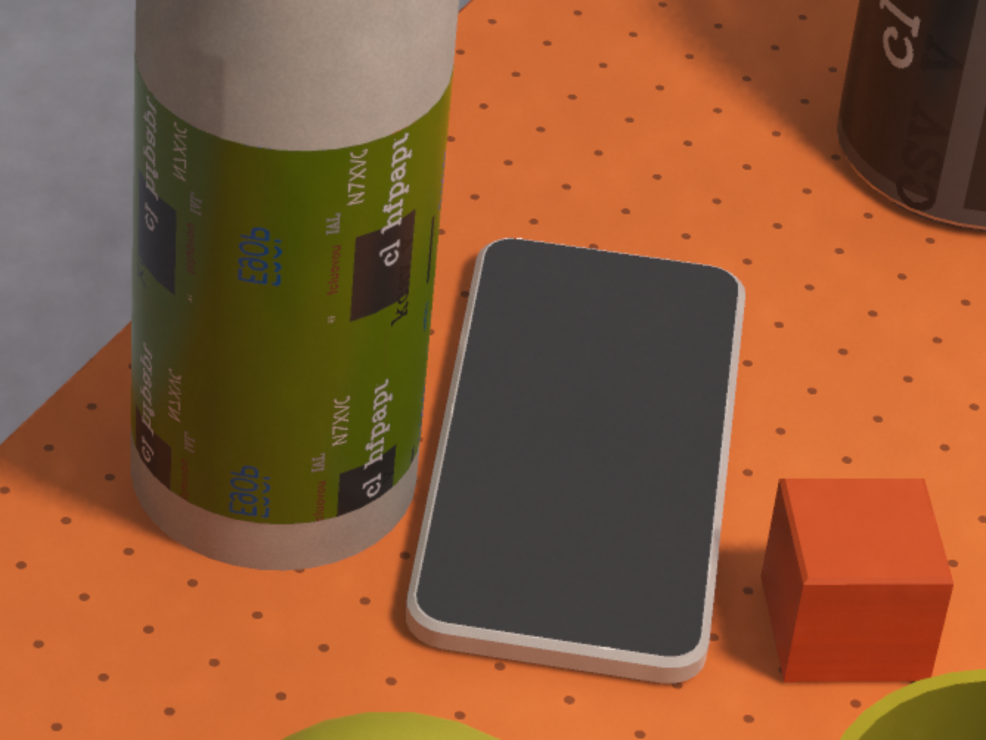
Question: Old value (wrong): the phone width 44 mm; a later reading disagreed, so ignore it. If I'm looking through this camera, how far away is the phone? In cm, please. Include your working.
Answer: Real size ≈ 6.8 cm
Edges: (440, 438), (725, 479)
Apparent size = √((725 - 440)² + (479 - 438)²) = 288 px
Focal length ≈ 3270 px
Depth = focal length × real size / apparent size = 3270 × 6.8 / 288 = 77.2 cm
